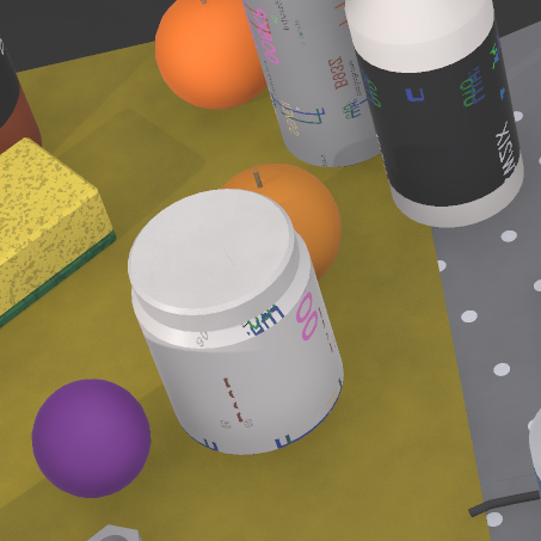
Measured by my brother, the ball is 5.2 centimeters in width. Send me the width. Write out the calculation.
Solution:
Real span = 5.2 cm (given)
No estimate is needed, so the answer is 5.2 cm.
